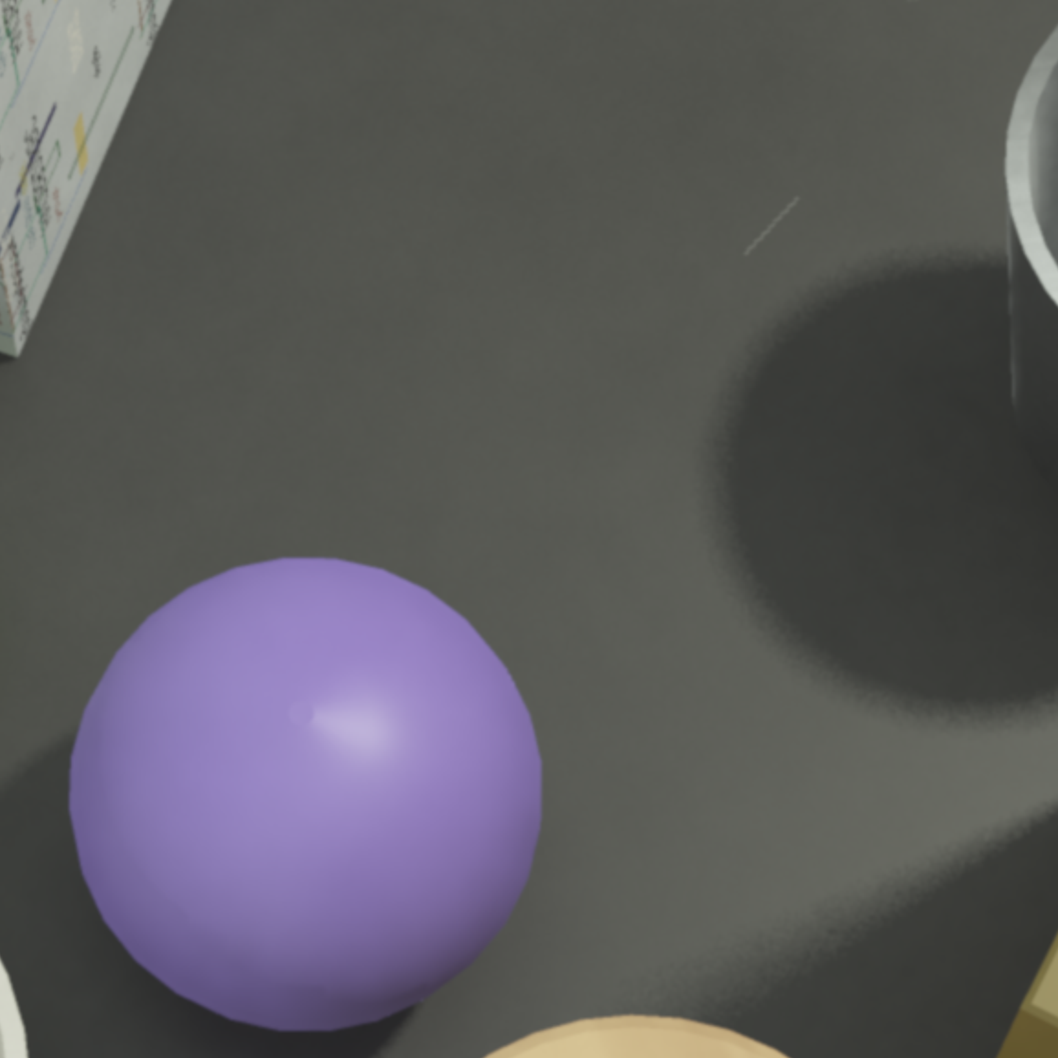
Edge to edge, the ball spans 65 millimetres.
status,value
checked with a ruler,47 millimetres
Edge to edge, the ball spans 47 millimetres.
